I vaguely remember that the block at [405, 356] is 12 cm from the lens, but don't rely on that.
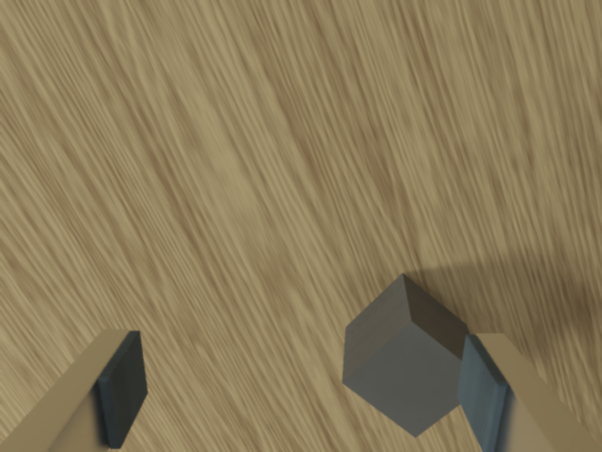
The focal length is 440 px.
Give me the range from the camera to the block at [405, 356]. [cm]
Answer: 15.8
